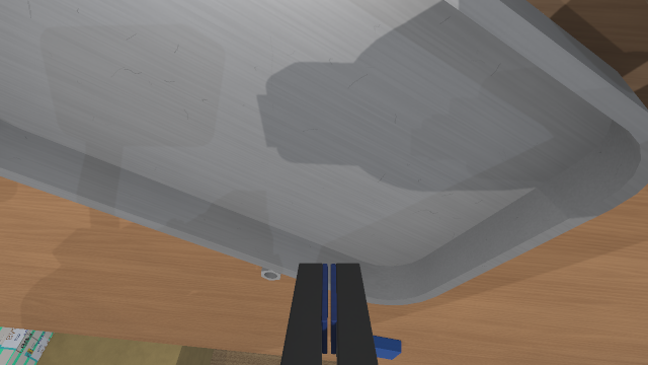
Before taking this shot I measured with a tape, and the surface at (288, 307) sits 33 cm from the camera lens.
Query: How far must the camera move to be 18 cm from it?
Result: 15 cm
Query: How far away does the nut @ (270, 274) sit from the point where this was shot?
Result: 27.8 cm
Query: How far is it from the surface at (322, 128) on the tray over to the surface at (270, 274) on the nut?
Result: 14.7 cm
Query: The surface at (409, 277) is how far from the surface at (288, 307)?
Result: 13.1 cm
